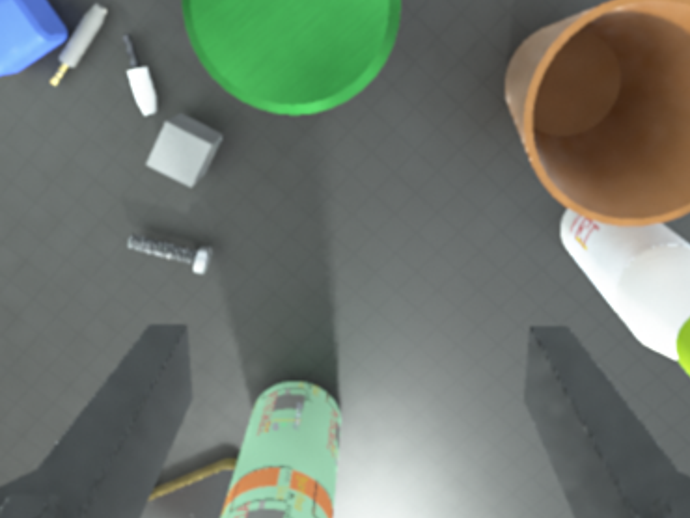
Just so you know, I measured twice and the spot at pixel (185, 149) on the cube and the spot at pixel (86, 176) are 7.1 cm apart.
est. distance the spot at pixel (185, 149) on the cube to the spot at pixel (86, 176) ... 7.1 cm
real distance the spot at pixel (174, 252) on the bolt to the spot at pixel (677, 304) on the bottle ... 24.4 cm
